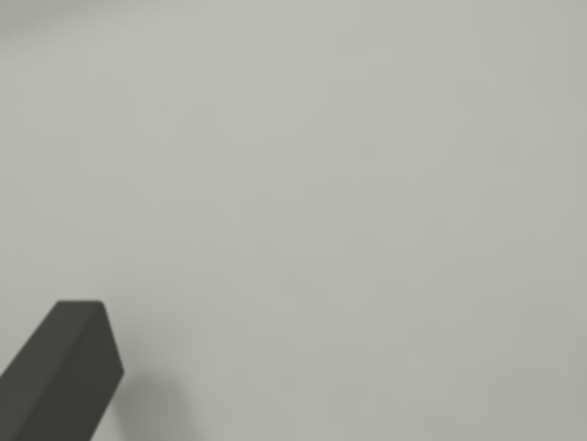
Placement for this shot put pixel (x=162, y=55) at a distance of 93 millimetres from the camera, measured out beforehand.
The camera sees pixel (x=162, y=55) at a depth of 93 millimetres.
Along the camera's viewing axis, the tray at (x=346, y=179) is 92 millimetres out.
